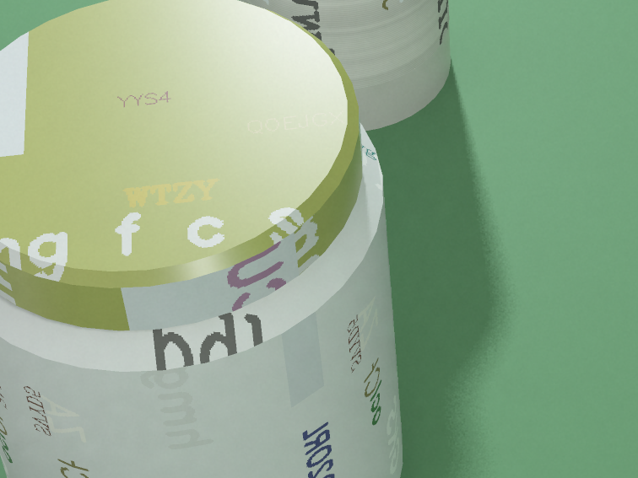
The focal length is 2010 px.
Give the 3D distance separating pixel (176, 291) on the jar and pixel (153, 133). 3.6 cm
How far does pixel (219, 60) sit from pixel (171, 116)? 1.7 cm
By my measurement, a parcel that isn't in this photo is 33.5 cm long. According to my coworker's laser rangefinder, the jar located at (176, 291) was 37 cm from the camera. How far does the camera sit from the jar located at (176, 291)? 37 cm
